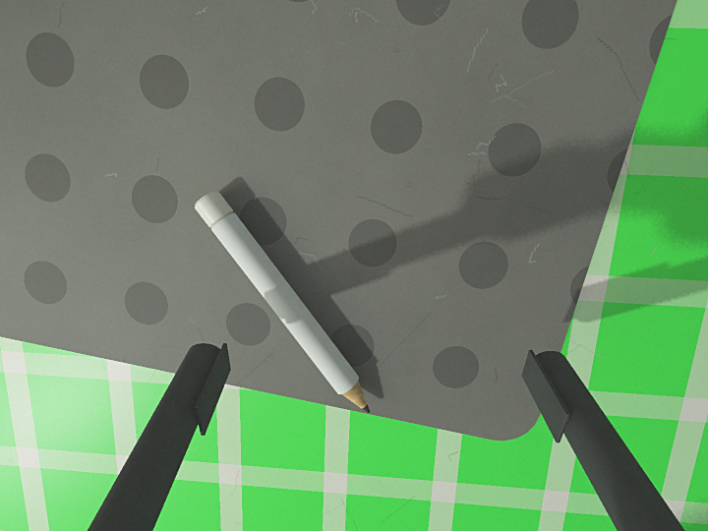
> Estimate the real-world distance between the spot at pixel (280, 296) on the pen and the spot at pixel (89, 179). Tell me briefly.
Roughly 9 cm.
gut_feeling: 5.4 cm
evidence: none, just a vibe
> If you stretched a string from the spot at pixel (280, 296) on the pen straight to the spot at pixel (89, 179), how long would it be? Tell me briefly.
Approximately 9 cm.
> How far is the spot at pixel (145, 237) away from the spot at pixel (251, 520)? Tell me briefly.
That's roughly 13.9 cm.
